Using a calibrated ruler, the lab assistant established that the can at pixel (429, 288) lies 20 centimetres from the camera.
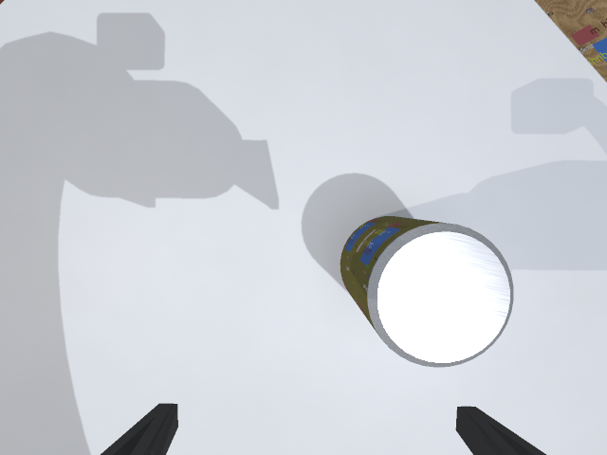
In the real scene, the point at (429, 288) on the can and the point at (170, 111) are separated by 21.8 centimetres, point to point.
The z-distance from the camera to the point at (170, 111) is 29.4 centimetres.
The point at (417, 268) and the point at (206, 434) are 22.2 centimetres apart.
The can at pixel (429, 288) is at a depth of 20 centimetres.
